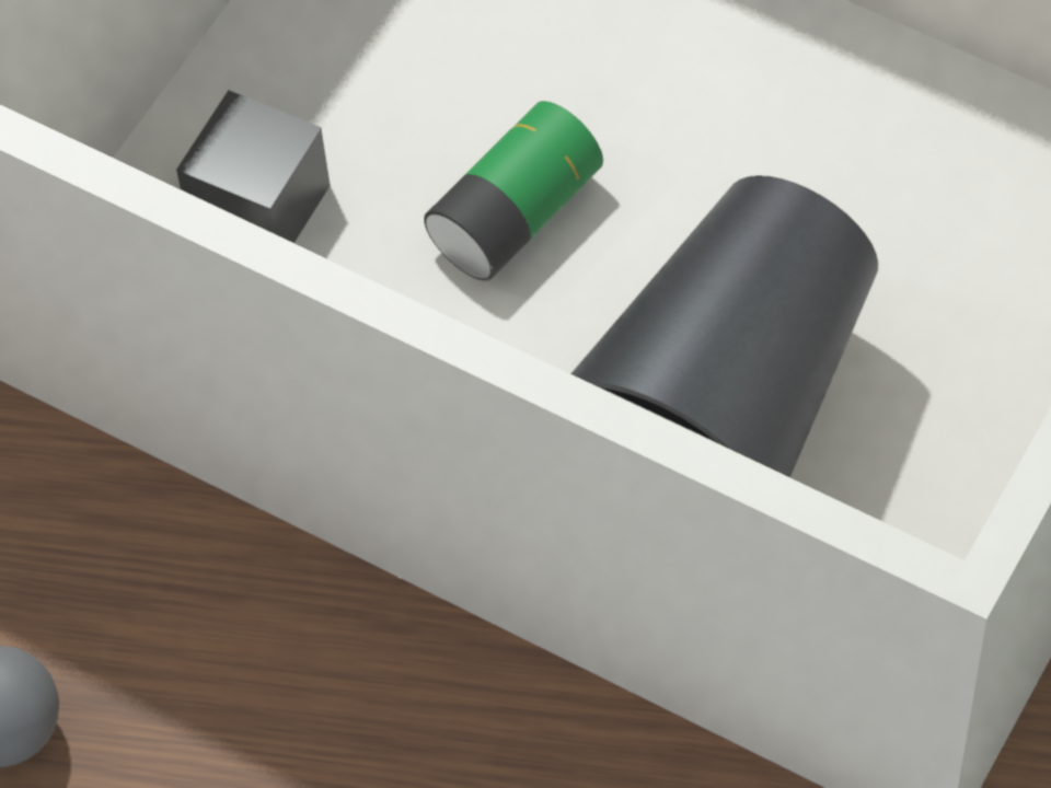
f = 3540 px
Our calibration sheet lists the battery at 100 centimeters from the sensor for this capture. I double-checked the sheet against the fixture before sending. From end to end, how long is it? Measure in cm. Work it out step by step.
Distance = 100.0 cm, as given
Edge pixels: (447, 257), (582, 122)
Span in the image = sqrt((582 - 447)^2 + (257 - 122)^2) = 191 px
True span = distance * span in the image / focal length = 100.0 * 191 / 3540 = 5.4 cm
